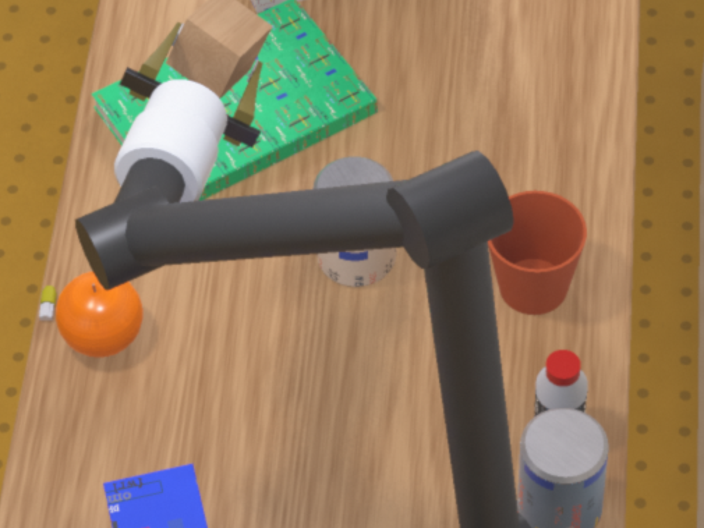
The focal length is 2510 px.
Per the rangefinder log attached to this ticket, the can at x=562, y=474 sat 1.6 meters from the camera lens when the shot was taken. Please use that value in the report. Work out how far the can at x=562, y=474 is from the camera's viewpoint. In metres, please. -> 1.6 meters
